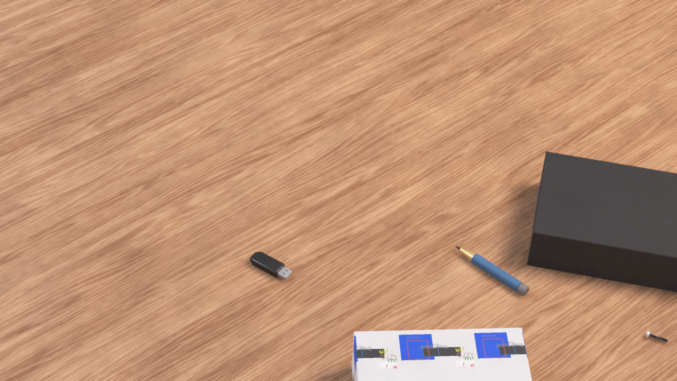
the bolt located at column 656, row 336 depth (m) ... 1.4
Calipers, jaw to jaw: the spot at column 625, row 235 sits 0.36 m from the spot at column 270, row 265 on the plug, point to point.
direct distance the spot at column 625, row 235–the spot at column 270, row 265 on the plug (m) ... 0.36
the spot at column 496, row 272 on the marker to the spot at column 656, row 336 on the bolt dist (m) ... 0.17
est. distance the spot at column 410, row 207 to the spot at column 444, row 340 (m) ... 0.23
